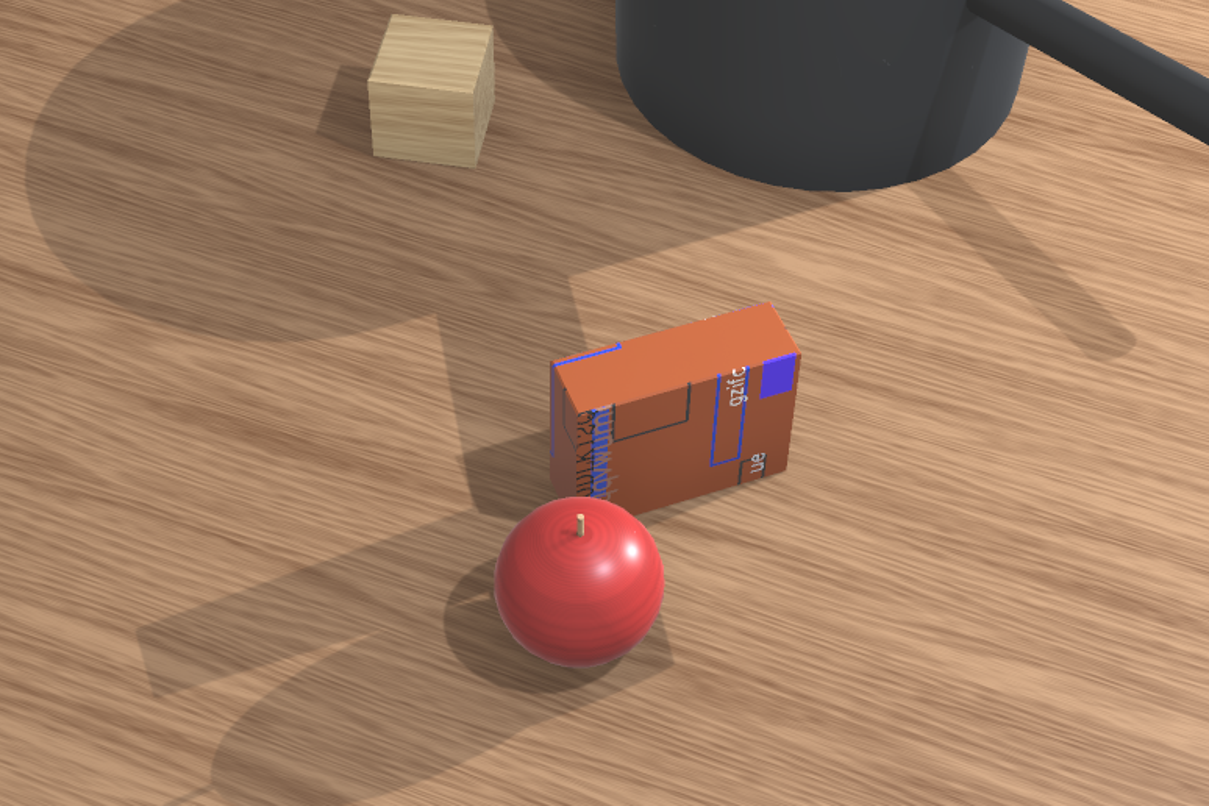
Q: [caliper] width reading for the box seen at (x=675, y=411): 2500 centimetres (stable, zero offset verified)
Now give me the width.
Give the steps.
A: 2500 centimetres can't be right, so I'll go by the picture.
Depth ~ 79.9 cm
Edge pixels: (550, 449), (797, 382)
Size in pixels = sqrt((797 - 550)**2 + (449 - 382)**2) = 256 px
Focal length ~ 2110 px
Actual size = depth * size in pixels / focal length = 79.9 * 256 / 2110 = 9.7 cm
